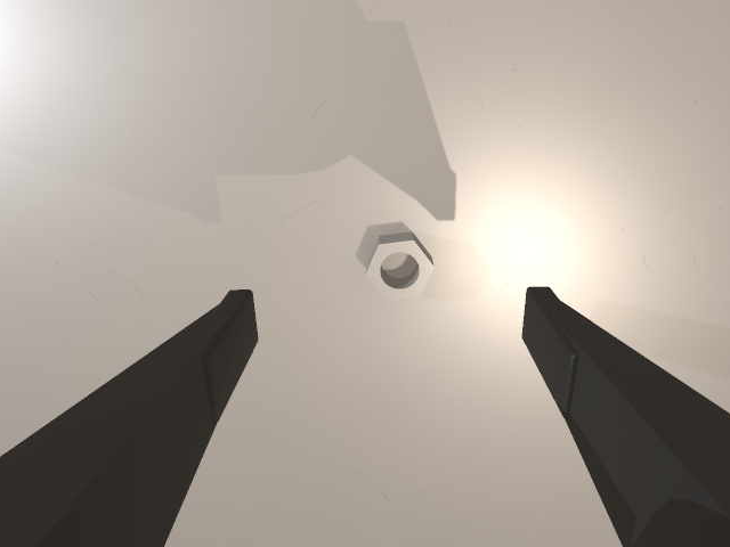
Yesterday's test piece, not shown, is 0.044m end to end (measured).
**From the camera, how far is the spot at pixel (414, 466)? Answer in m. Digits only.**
0.263

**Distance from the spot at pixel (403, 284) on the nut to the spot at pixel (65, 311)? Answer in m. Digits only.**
0.159

